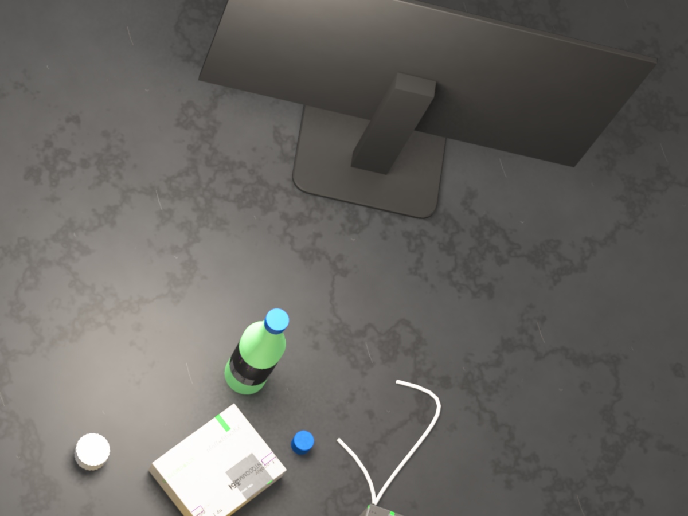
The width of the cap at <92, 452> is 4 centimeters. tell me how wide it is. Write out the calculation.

Real span ≈ 4.0 cm, as given
No estimate is needed, so the answer is 4.0 cm.
